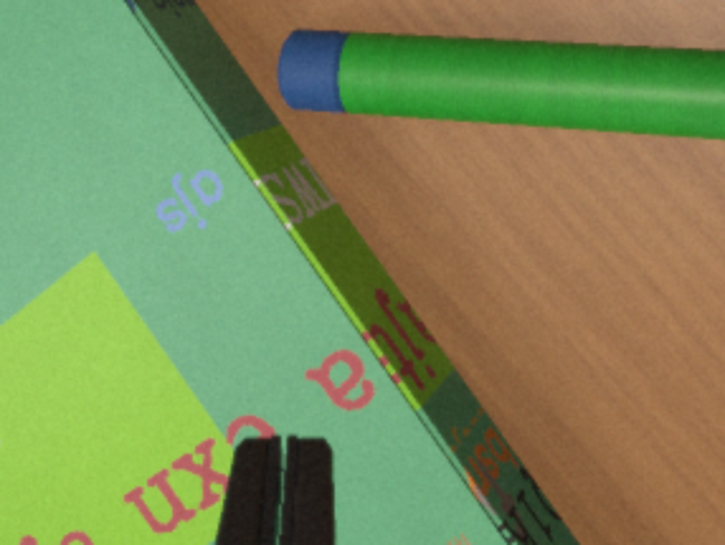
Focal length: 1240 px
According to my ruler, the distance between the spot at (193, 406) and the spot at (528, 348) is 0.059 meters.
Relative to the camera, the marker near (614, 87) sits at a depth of 0.187 meters.
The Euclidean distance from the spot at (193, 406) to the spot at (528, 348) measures 0.059 meters.
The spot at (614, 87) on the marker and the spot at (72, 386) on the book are 0.11 meters apart.
